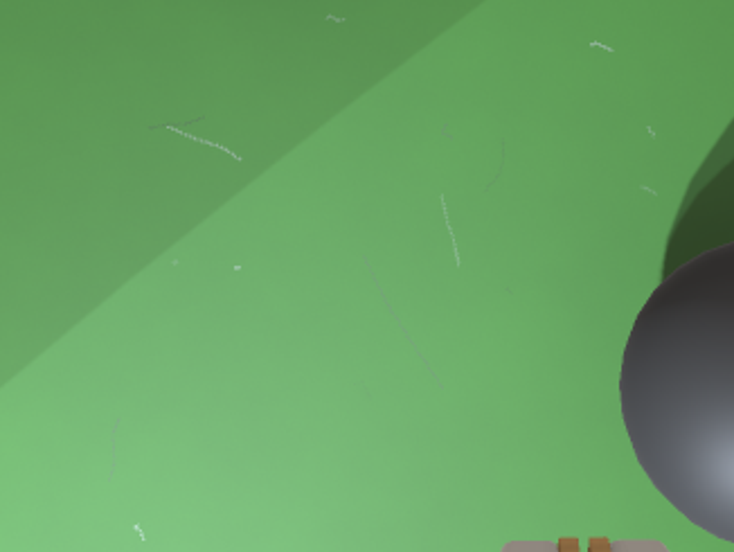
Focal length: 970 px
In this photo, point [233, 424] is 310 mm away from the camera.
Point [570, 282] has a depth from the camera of 284 mm.
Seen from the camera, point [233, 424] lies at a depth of 310 mm.
